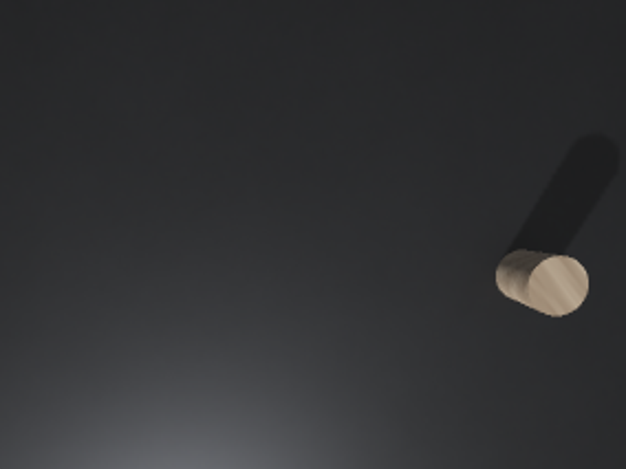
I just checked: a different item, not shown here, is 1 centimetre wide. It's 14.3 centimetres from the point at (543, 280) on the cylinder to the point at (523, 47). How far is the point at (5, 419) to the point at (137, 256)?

~14.1 centimetres

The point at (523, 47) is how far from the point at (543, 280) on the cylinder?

14.3 centimetres

